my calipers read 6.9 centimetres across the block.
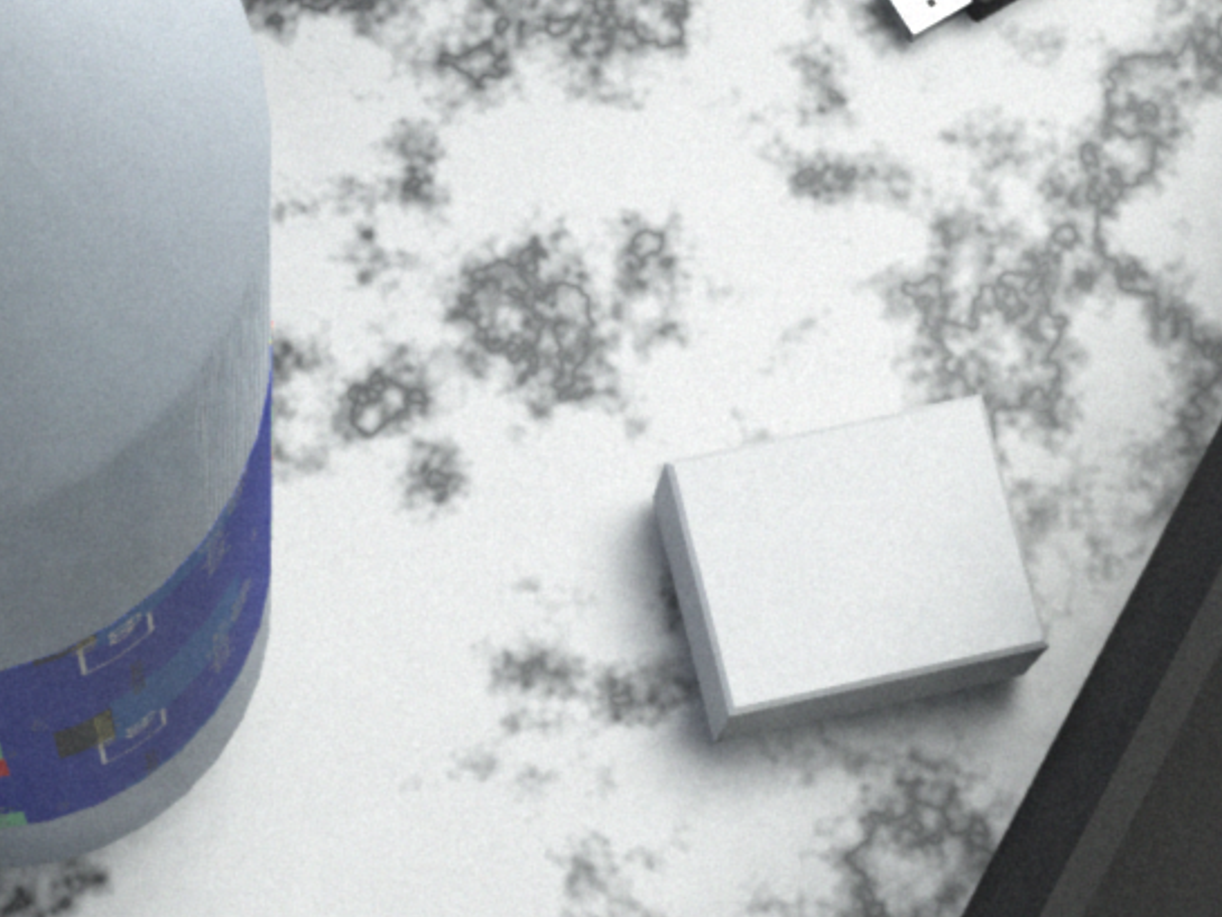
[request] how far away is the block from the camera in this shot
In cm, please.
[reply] 83.6
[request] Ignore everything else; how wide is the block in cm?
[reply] 6.9
